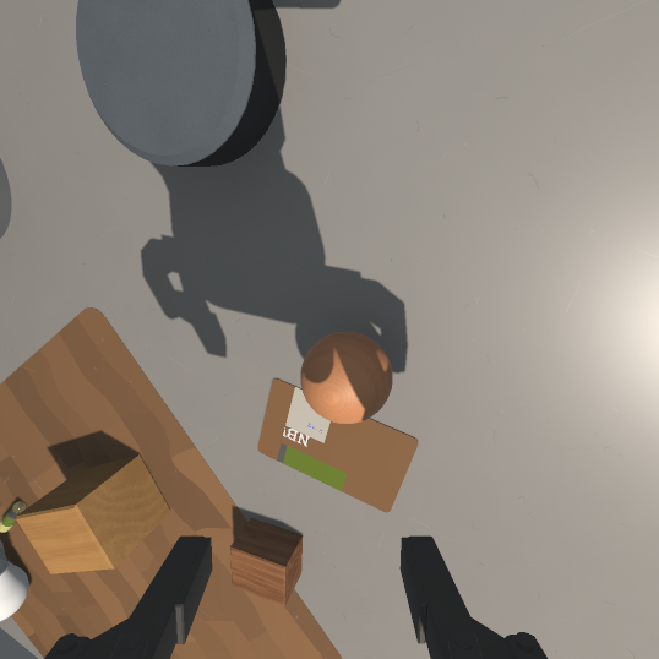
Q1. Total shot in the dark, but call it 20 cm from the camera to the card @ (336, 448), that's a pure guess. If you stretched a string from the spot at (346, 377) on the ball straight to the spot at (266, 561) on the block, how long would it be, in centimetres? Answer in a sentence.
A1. From the spot at (346, 377) on the ball to the spot at (266, 561) on the block it is 14.5 centimetres.

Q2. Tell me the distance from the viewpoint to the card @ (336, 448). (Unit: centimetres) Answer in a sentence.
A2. The card @ (336, 448) sits 24.6 centimetres from the camera.

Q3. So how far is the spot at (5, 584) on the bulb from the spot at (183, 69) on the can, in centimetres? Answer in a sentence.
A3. The 3D distance between the spot at (5, 584) on the bulb and the spot at (183, 69) on the can comes to 46.1 centimetres.

